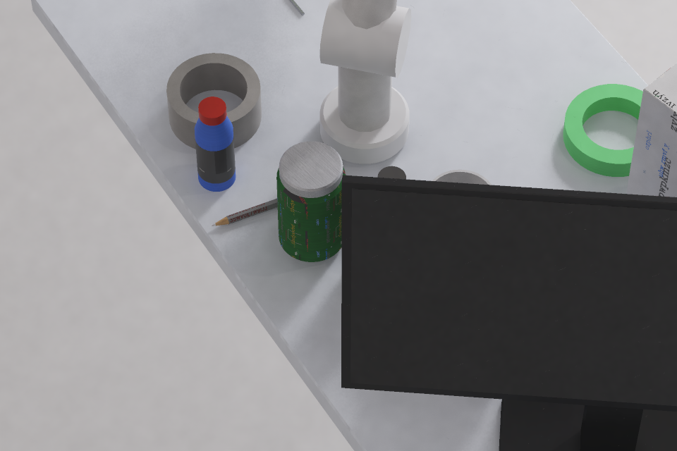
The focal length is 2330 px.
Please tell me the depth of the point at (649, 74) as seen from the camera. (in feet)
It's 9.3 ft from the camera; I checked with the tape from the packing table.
9.3 ft.

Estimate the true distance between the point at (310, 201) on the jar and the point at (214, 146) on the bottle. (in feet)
Roughly 0.3 ft.

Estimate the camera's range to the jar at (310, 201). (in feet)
Roughly 5.8 ft.

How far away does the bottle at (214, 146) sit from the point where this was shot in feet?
Roughly 6 ft.

